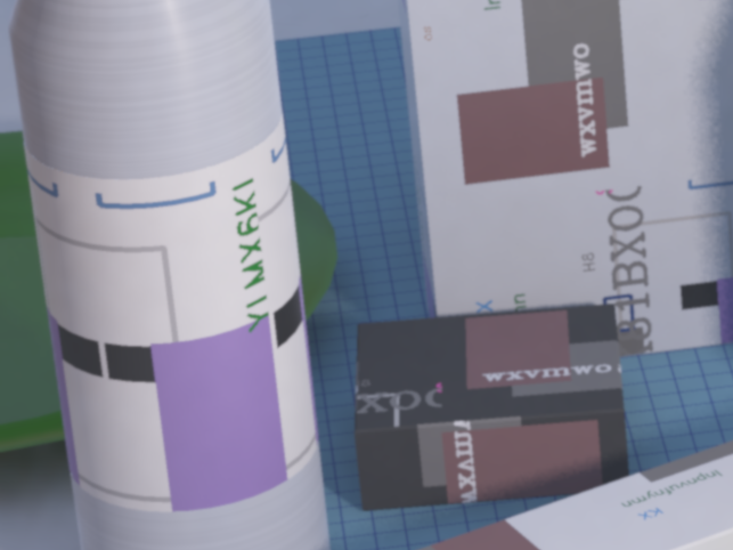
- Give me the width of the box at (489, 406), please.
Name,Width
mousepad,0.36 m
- 0.08 m.
